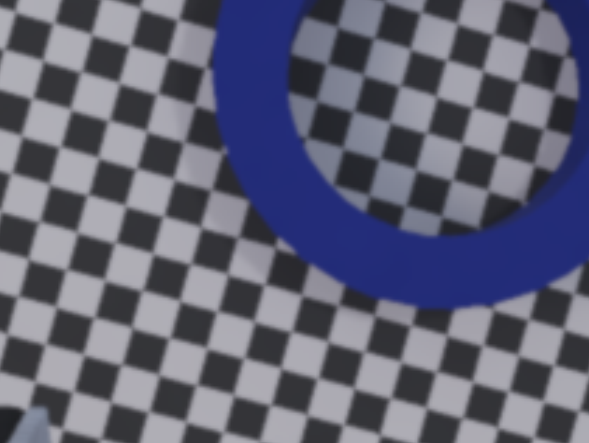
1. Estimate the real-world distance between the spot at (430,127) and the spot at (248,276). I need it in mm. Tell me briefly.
Looks like 61 mm.
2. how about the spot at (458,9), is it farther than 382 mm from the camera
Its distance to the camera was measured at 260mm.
no
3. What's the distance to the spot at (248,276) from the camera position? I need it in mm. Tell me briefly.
Depth: 258 mm.
